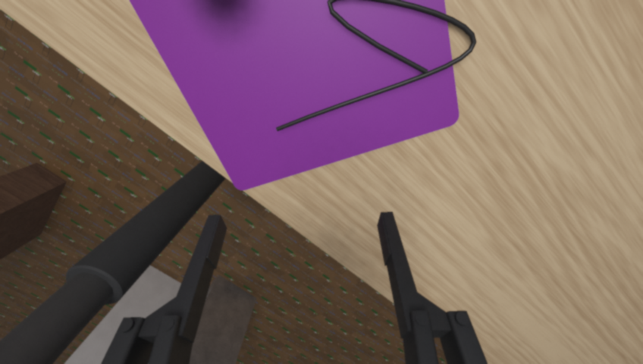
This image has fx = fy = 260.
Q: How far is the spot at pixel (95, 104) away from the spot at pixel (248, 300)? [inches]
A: Approximately 55.7 in.
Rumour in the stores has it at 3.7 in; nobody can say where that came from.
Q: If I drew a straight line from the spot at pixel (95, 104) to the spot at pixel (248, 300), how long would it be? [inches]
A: Approximately 55.7 in.
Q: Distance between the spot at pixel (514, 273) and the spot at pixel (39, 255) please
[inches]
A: Approximately 102.2 in.
